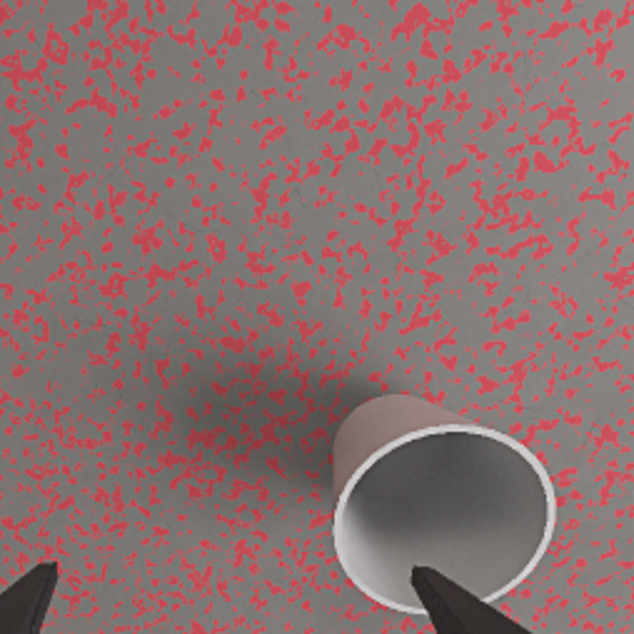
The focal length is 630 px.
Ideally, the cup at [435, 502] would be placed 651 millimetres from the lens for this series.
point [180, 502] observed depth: 339 millimetres.
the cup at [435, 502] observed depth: 339 millimetres.
